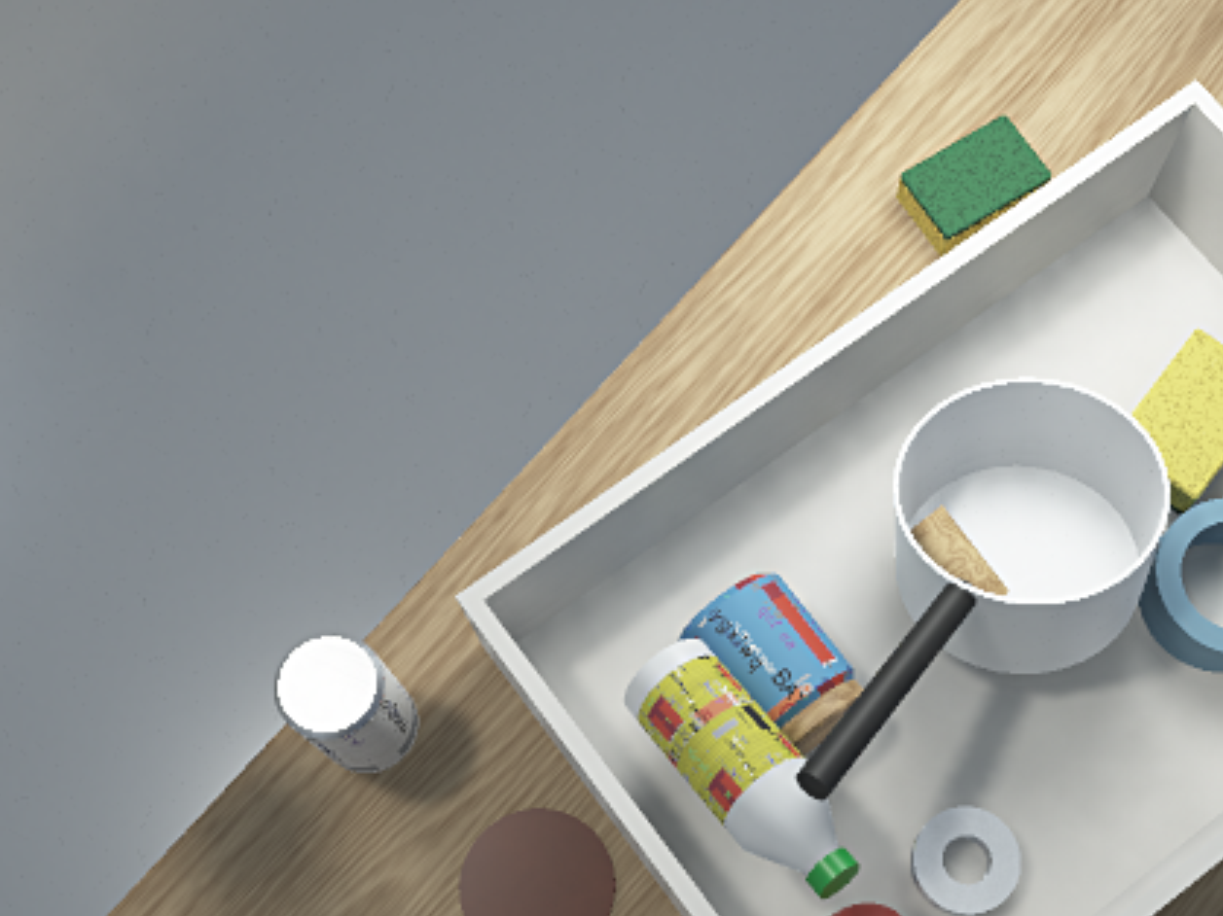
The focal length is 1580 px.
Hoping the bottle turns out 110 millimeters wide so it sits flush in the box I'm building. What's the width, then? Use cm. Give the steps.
Distance from the camera ≈ 92.8 cm
Edges: (707, 806), (786, 740)
Span in the image = √((786 - 707)² + (806 - 740)²) = 103 px
Physical span = distance from the camera · span in the image / focal length = 92.8 · 103 / 1580 = 6.0 cm
